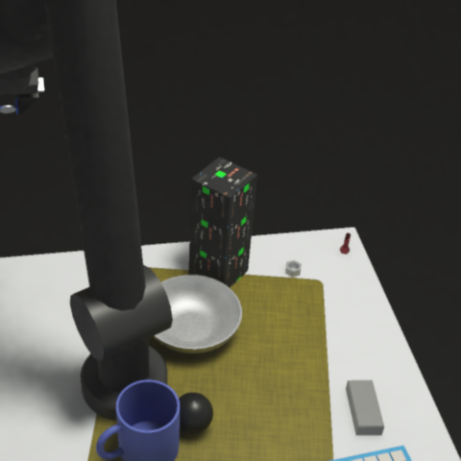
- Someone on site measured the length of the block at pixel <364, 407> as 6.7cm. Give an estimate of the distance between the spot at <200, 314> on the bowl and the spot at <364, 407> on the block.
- Around 24.2cm.
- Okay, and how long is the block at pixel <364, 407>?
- 6.7cm.
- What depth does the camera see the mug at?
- Around 92.9cm.
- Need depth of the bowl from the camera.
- Around 106.1cm.
